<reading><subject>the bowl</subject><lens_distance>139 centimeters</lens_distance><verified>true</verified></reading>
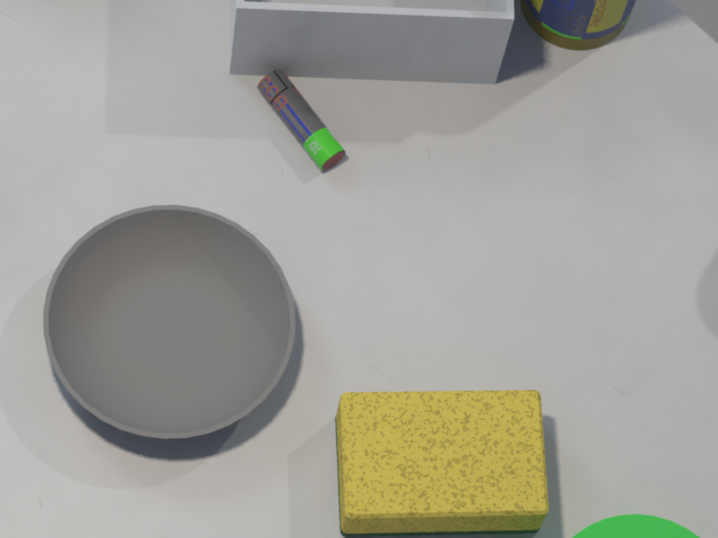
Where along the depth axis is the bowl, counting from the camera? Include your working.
Depth: about 139.0 cm (from the question)
Answer: 139.0 cm
